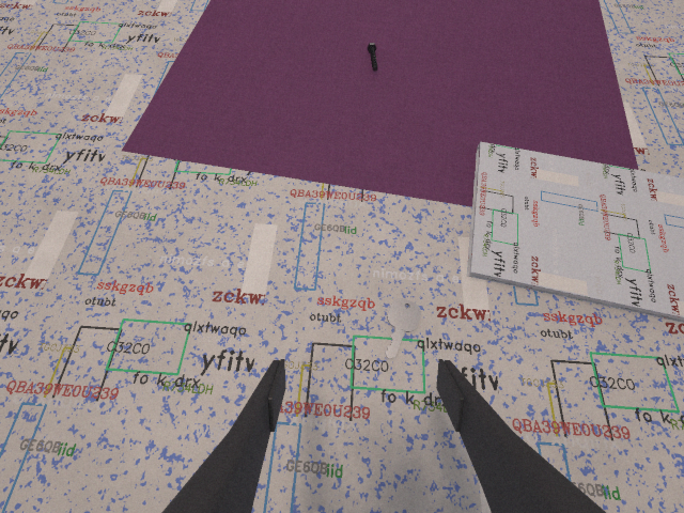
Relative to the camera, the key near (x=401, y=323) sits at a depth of 23 cm.
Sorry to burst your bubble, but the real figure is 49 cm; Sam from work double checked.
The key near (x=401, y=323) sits 49 cm from the camera.
